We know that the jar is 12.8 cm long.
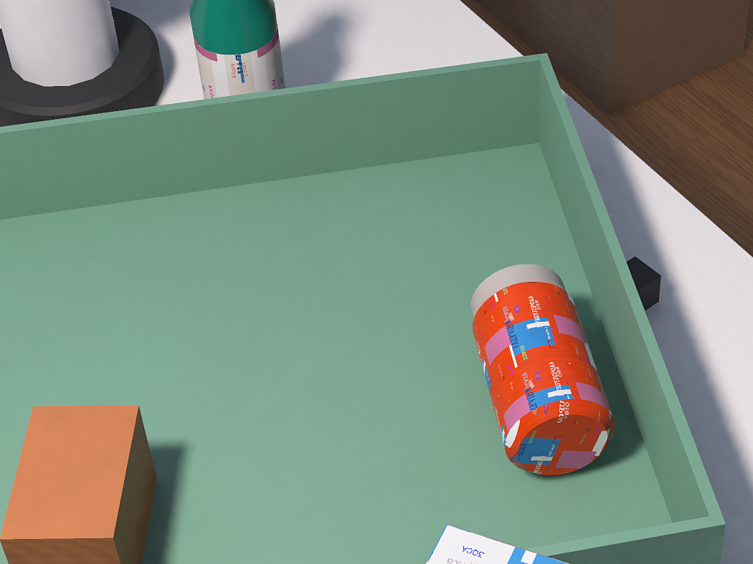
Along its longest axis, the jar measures 12.8 cm.
